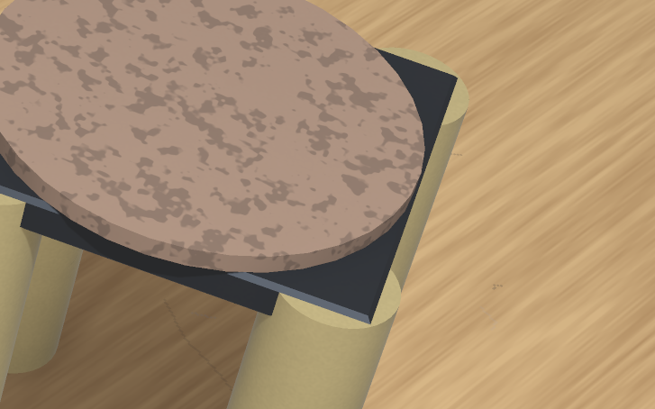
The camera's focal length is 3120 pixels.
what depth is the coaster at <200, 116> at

About 0.591 m.

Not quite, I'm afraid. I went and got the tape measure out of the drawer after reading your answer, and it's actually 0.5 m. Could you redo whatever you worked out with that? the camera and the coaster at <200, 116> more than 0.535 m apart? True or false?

False.

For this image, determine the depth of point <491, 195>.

About 0.65 m.

